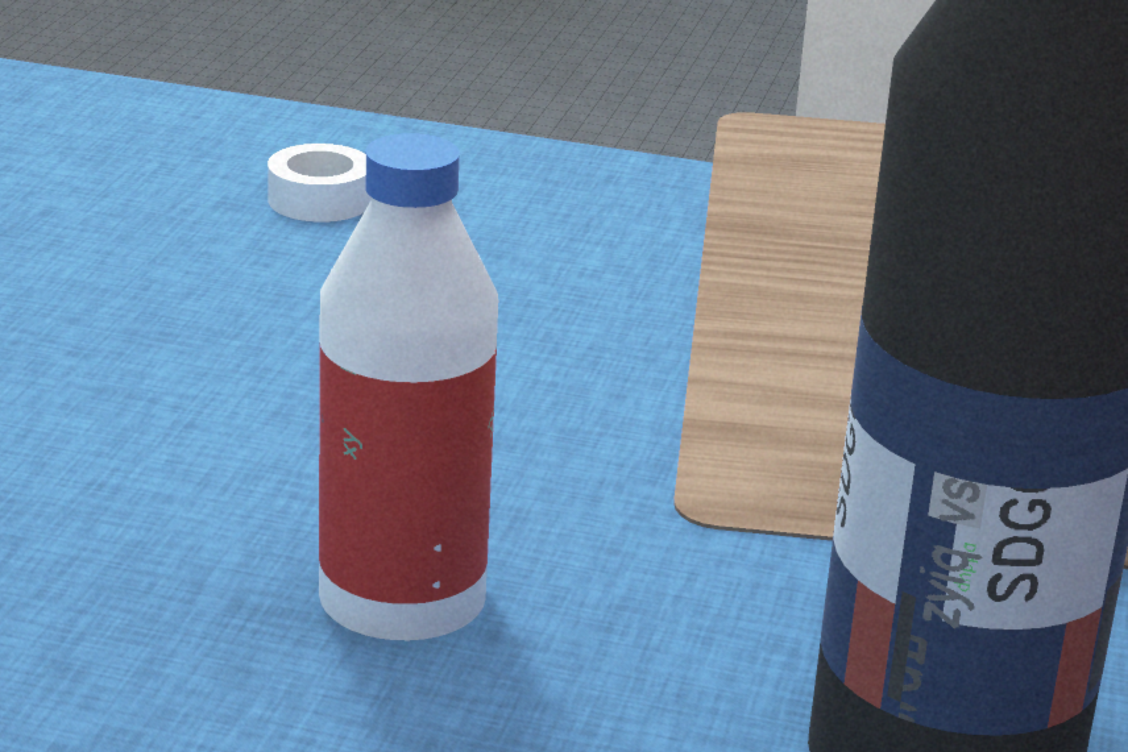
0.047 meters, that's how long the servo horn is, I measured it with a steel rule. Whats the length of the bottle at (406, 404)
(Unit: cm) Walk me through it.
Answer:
Depth: about 79.2 cm
Endpoints: (400, 639), (413, 134)
Size in pixels = sqrt((413 - 400)^2 + (639 - 134)^2) = 505 px
Focal length: about 2380 px
True size = depth * size in pixels / focal length = 79.2 * 505 / 2380 = 16.8 cm
